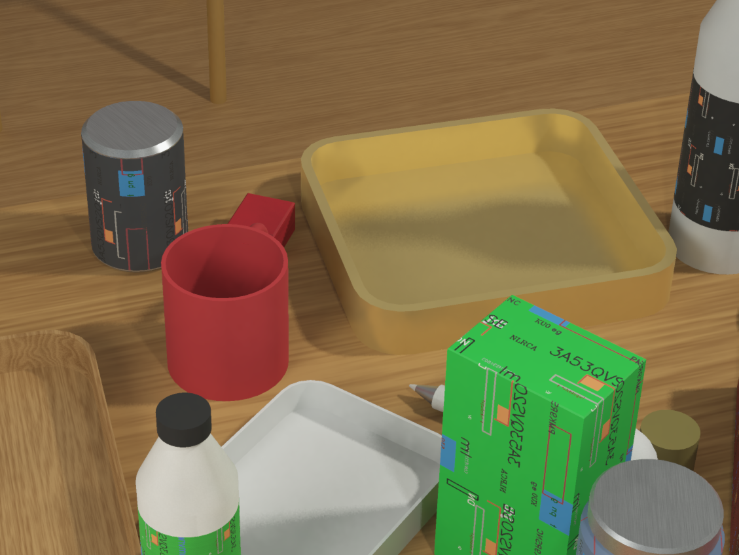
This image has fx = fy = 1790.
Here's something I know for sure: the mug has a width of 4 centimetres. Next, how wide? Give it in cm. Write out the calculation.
True size = 4.0 cm (from the question)
So the width is 4.0 cm.
